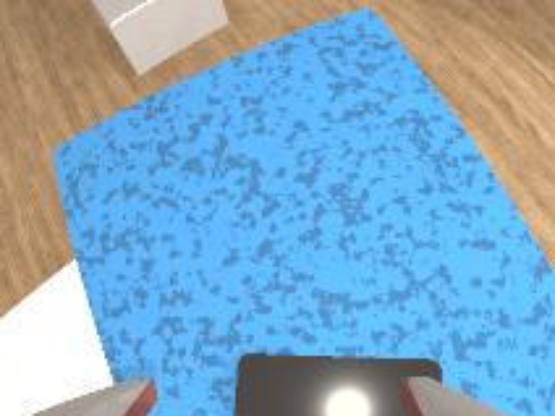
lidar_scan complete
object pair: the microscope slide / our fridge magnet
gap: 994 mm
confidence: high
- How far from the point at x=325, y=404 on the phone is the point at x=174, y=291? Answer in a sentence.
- Taking depth into account, the point at x=325, y=404 on the phone and the point at x=174, y=291 are 158 mm apart.
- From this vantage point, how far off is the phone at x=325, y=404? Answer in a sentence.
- The phone at x=325, y=404 is at a depth of 334 mm.
